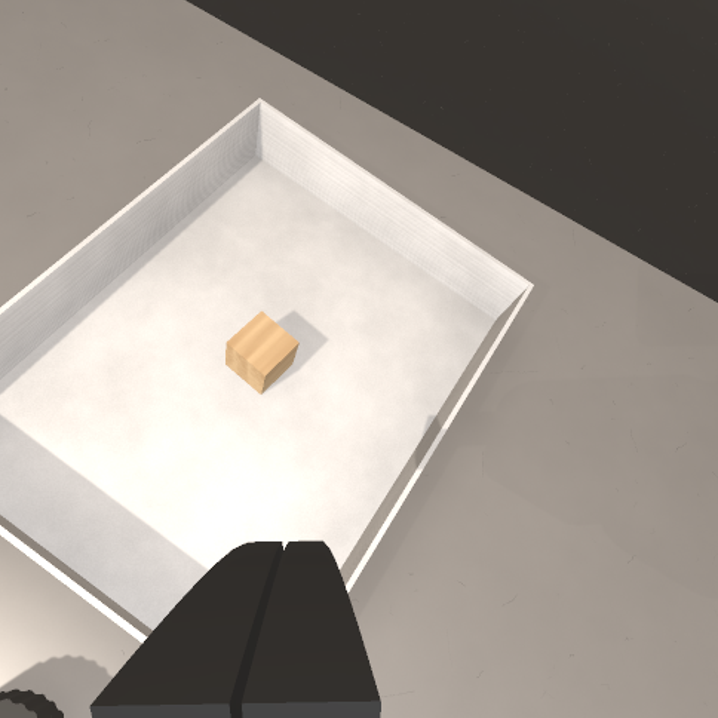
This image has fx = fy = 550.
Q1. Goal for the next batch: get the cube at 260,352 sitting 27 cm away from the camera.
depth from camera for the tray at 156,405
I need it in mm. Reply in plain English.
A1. Roughly 279 millimeters.

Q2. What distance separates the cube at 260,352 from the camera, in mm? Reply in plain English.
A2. Depth: 277 millimeters.

